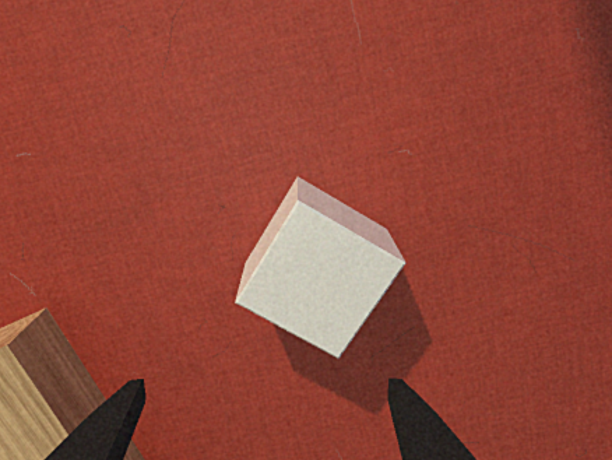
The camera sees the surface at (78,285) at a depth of 20.4 centimeters.
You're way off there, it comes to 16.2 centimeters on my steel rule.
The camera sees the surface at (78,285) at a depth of 16.2 centimeters.
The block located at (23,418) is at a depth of 14.7 centimeters.
